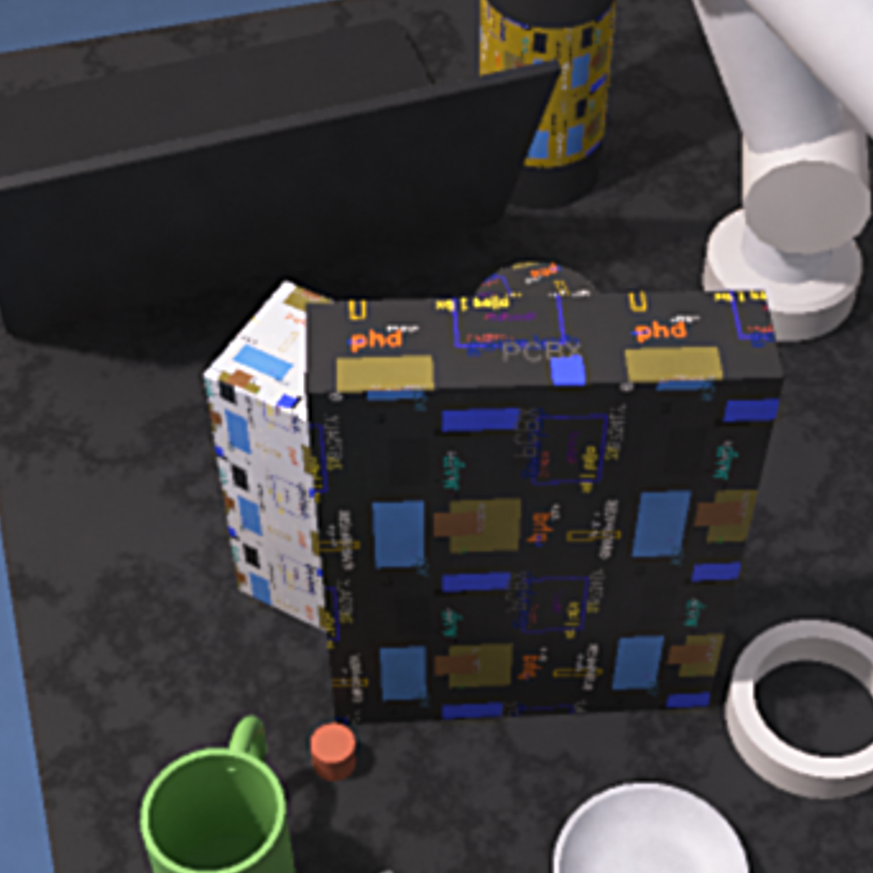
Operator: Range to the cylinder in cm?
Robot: approximately 90.5cm
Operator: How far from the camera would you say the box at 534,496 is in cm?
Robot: approximately 79.1cm
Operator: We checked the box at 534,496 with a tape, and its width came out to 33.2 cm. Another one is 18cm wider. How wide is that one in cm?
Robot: 51.2cm
